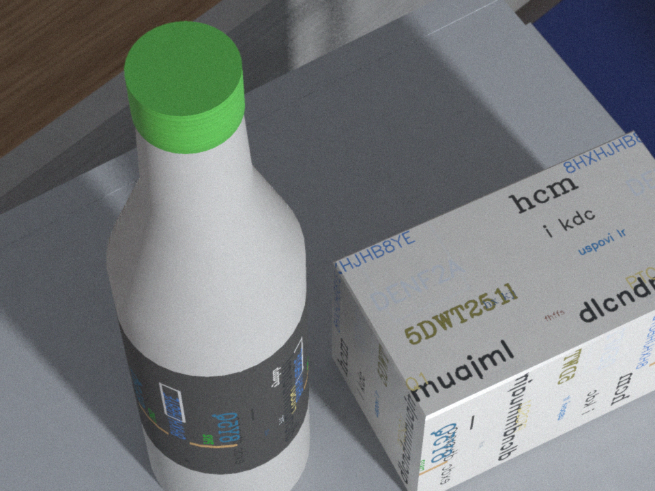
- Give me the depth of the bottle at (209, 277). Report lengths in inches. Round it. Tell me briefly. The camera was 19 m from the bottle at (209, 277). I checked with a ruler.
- Roughly 19 inches. The 19 m figure must have the wrong number or unit.
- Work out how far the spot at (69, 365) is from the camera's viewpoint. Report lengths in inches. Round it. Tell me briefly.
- The camera is 26 inches from the spot at (69, 365).
